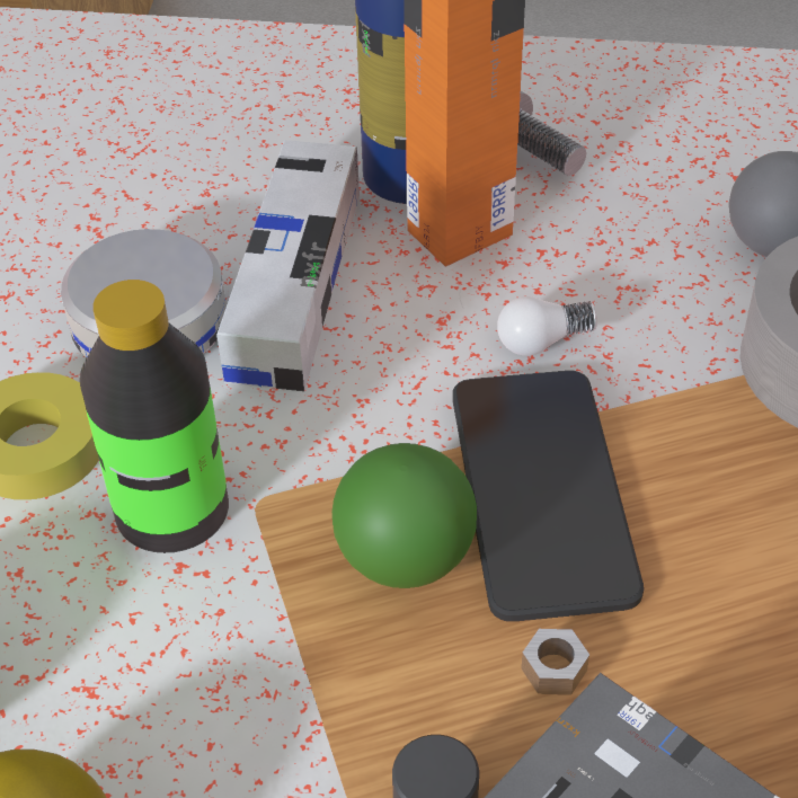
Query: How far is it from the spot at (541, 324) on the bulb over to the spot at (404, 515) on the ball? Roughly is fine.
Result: 17cm
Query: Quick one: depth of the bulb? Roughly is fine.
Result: 77cm
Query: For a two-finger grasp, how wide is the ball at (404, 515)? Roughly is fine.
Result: 6cm
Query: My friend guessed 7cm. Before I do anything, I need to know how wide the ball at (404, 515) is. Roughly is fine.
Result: 6cm
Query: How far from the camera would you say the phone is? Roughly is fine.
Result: 72cm
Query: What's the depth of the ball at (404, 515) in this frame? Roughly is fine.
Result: 64cm
